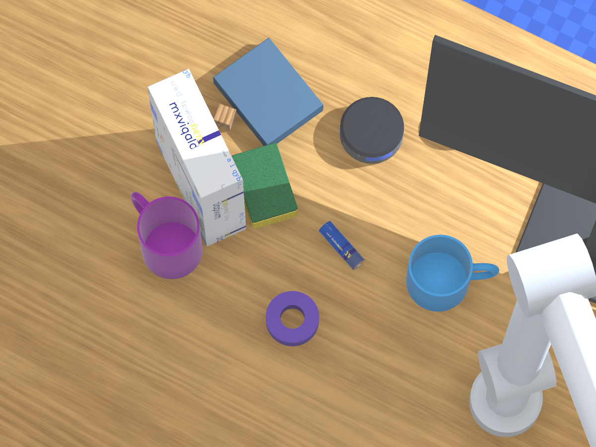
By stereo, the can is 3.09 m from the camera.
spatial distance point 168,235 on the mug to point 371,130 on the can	0.28 m
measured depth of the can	3.09 m
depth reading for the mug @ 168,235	3.08 m
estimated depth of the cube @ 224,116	3.11 m
